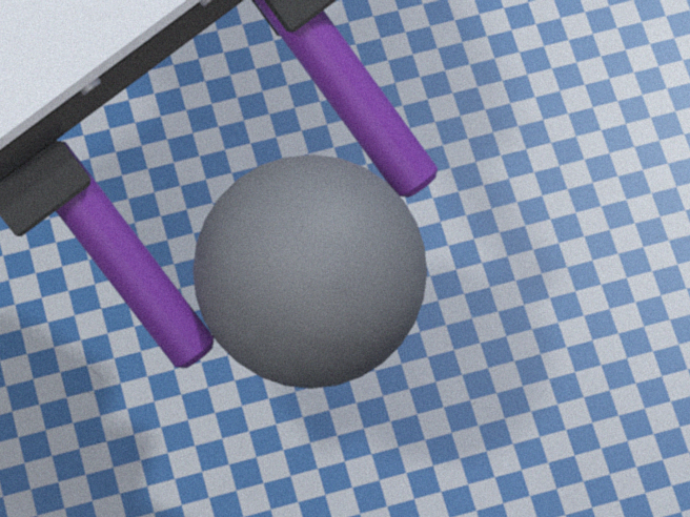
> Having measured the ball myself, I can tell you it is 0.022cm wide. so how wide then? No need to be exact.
It looks closer to 6cm, so I'd double-check that 0.022cm.
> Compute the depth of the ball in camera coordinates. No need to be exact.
About 46cm.
